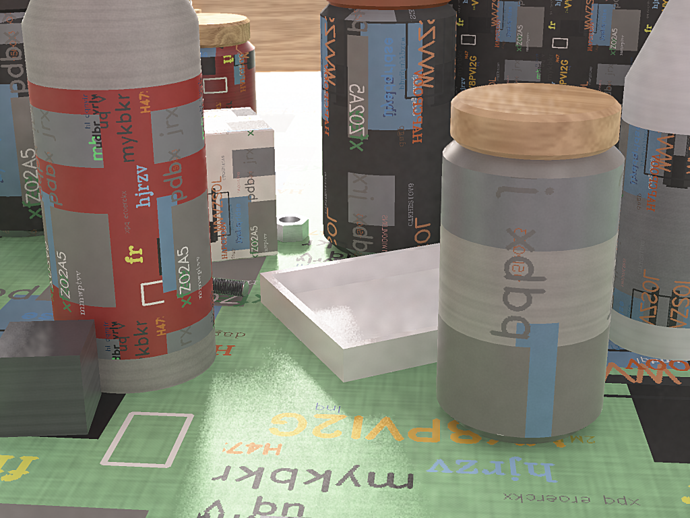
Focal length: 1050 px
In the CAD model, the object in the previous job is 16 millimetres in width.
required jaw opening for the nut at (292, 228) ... 18 millimetres
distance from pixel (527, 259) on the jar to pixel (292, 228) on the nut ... 255 millimetres
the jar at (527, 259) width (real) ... 61 millimetres
